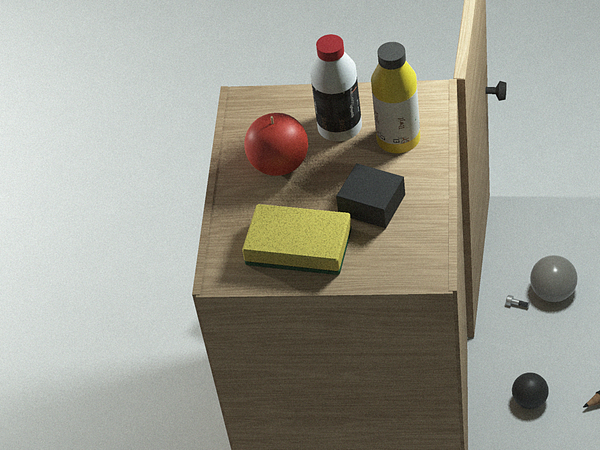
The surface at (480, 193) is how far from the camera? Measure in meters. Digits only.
2.19
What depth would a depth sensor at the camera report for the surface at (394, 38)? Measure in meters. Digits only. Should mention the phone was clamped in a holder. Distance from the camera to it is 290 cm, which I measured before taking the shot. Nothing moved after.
2.9
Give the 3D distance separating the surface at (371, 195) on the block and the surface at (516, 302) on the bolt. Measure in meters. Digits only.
0.67
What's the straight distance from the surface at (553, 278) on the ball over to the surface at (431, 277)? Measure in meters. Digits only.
0.65
